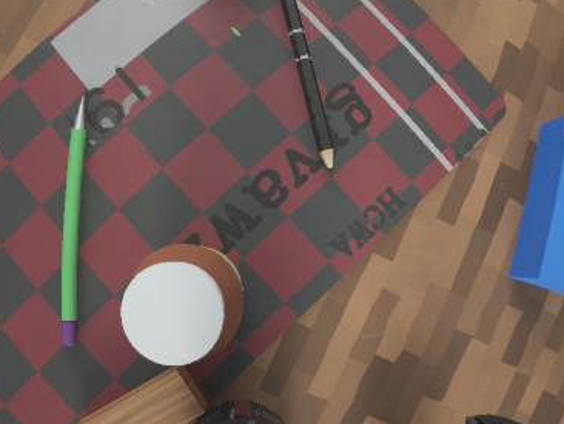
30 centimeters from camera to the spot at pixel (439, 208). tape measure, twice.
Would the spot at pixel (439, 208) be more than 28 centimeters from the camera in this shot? yes
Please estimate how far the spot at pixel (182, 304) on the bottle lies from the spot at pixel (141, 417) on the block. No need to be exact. 13 centimeters
